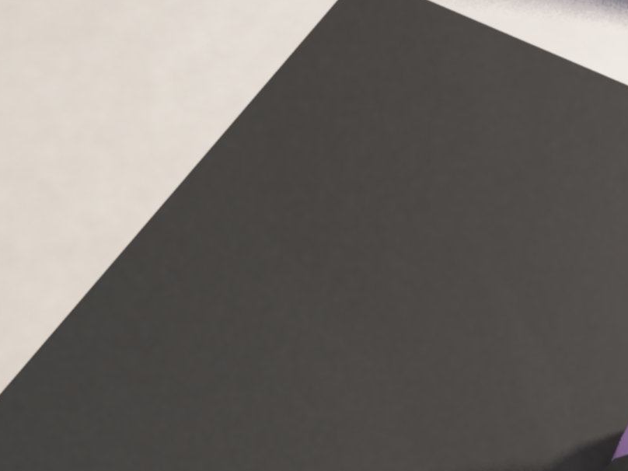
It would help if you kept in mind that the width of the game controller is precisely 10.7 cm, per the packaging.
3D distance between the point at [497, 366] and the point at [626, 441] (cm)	8.4
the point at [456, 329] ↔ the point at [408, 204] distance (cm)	8.4
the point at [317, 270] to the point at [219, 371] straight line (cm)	8
